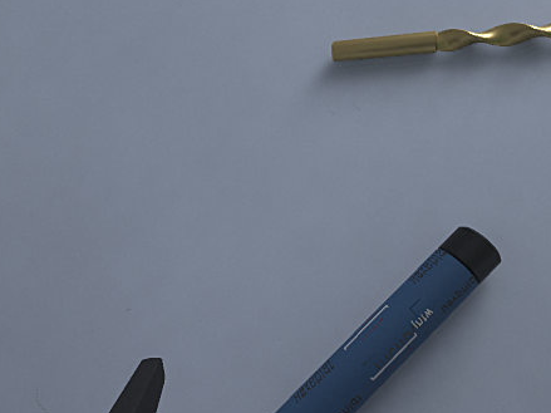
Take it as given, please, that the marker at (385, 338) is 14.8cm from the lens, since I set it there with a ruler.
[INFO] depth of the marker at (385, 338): 14.8cm.
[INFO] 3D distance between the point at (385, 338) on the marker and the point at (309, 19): 17.7cm.
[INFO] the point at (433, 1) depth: 22cm.
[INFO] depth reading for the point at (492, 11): 20.6cm.
